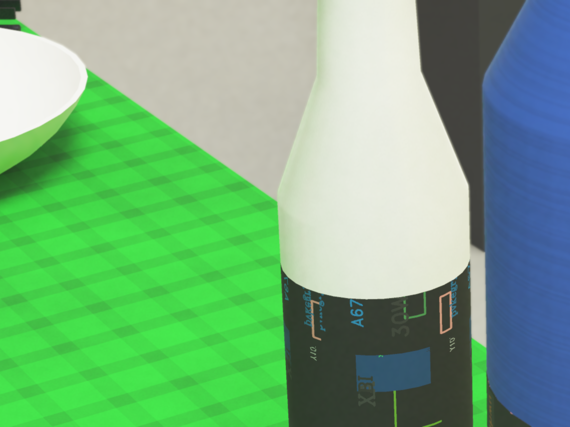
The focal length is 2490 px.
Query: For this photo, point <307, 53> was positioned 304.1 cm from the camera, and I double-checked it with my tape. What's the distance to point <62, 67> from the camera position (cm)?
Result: 94.2 cm
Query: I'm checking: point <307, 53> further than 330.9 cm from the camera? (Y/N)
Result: N
